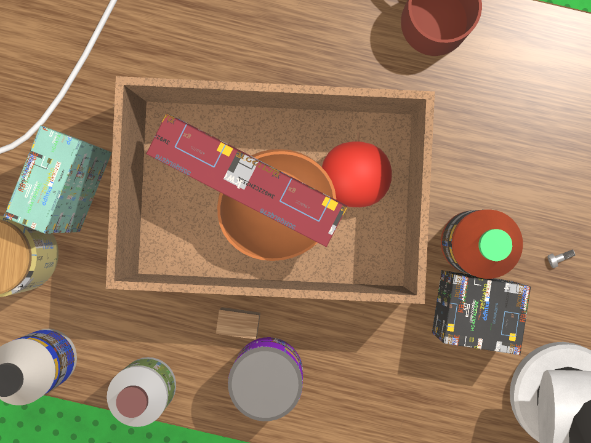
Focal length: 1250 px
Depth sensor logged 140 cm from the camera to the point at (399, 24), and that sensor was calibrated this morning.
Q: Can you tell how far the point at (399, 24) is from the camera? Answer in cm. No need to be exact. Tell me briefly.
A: The distance between the lens and the point at (399, 24) is 140 cm.
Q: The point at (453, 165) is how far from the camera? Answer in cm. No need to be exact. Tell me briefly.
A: The distance between the lens and the point at (453, 165) is 140 cm.
